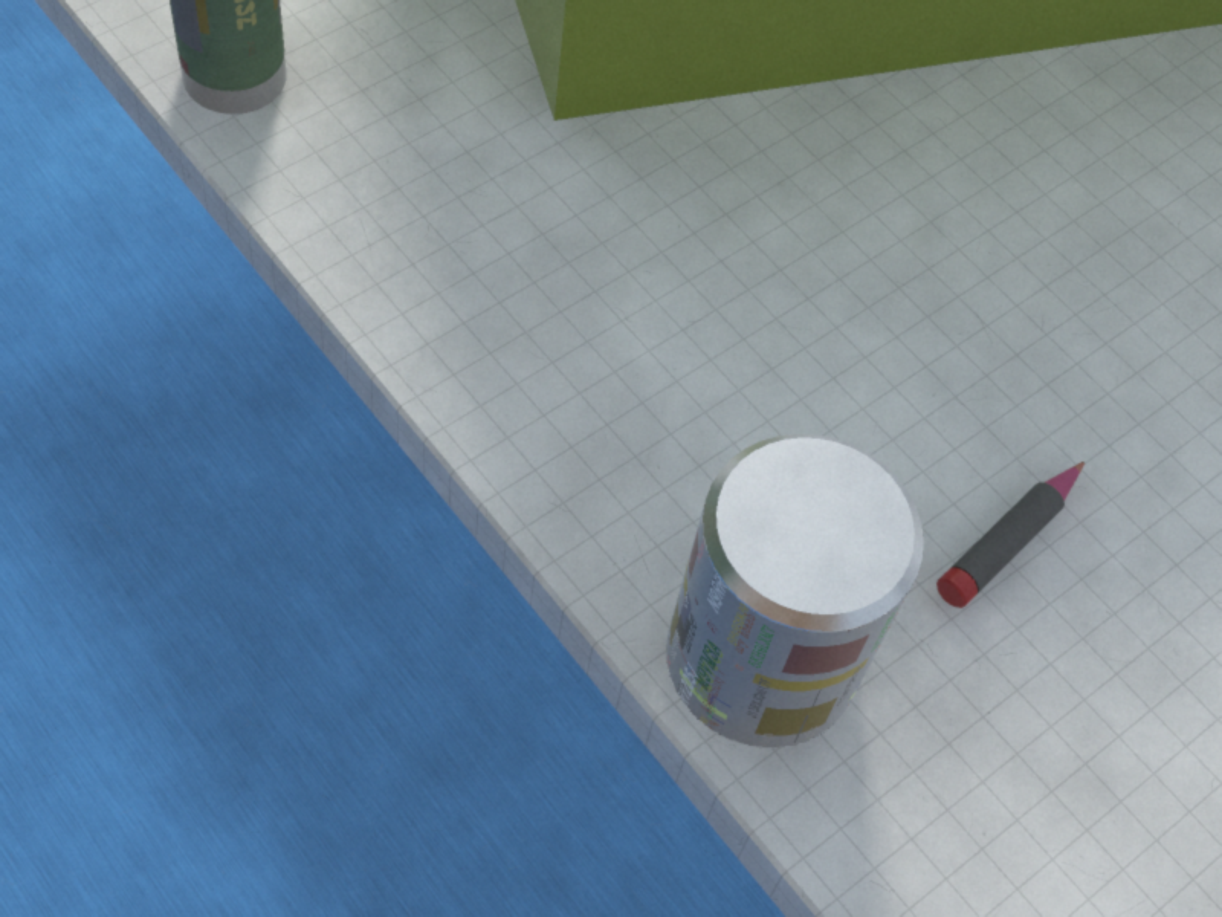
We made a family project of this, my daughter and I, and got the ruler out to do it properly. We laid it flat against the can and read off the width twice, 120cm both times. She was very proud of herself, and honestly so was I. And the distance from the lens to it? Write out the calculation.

120cm can't be right, so I'll go by the picture.
Physical size ≈ 7.2 cm
Endpoints: (693, 540), (882, 640)
Size in the image = sqrt((882 - 693)^2 + (640 - 540)^2) = 214 px
Focal length ≈ 1790 px
Distance = focal length * physical size / size in the image = 1790 * 7.2 / 214 = 60.2 cm
